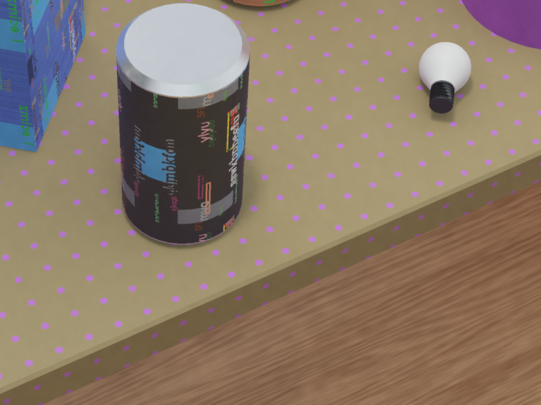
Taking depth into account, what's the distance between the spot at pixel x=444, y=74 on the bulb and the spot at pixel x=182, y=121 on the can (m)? ~0.202 m
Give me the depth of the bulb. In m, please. ~0.832 m
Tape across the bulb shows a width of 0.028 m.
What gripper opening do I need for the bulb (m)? 0.028 m
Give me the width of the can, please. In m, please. ~0.064 m
